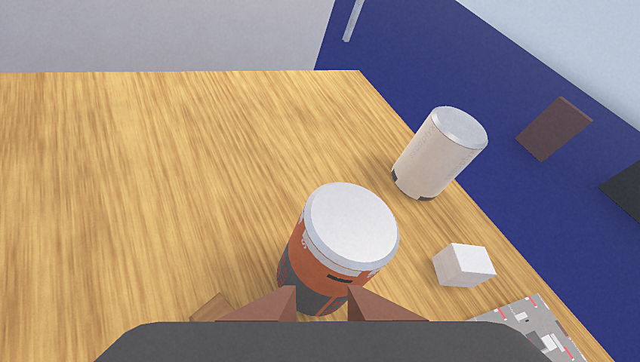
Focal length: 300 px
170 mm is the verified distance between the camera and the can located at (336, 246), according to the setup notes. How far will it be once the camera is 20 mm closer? 150 mm.
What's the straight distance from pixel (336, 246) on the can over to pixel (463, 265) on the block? Around 159 mm.
